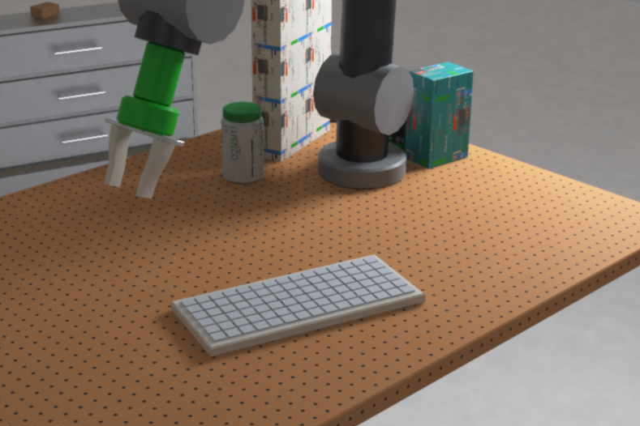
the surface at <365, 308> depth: 5ft
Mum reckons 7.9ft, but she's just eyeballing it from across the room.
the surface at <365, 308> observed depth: 5ft
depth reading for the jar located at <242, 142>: 6.2ft
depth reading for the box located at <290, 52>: 6.4ft
